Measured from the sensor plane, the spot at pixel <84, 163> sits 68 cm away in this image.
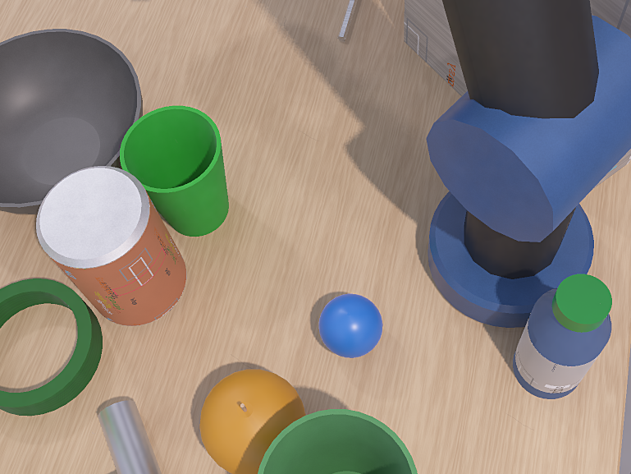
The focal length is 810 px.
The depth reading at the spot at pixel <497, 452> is 55 cm.
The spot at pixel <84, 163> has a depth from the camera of 68 cm.
